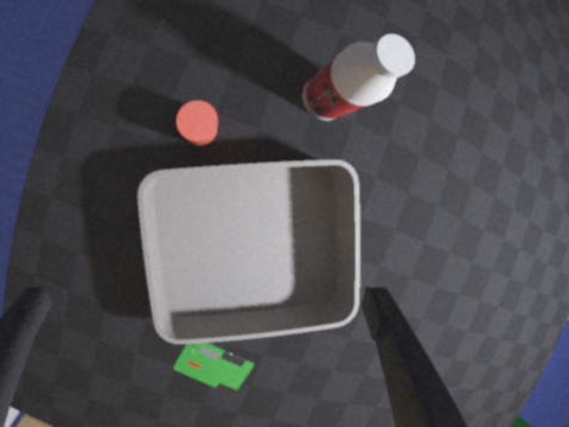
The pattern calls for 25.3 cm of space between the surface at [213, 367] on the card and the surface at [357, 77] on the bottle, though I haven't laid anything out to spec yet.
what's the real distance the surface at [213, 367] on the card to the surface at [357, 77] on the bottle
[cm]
35.2 cm

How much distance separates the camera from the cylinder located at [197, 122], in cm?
29.7 cm

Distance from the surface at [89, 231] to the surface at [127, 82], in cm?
17 cm

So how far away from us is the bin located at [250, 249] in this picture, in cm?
37.7 cm

